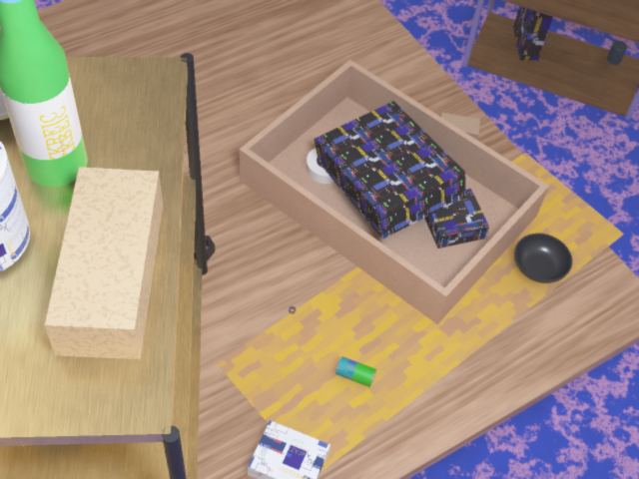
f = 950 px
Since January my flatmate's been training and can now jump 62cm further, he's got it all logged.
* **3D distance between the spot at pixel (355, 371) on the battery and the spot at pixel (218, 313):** 21.4cm
